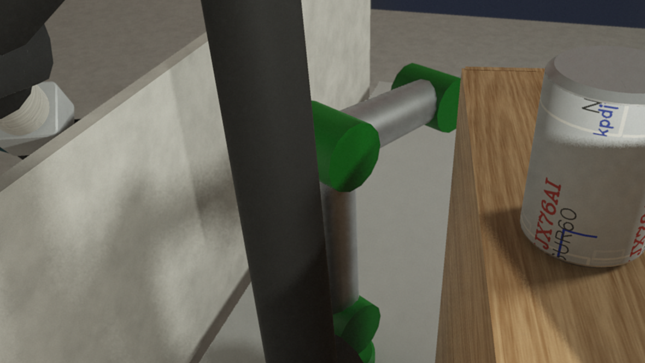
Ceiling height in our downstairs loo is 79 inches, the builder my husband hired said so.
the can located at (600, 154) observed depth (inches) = 12.8
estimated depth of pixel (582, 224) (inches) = 13.7
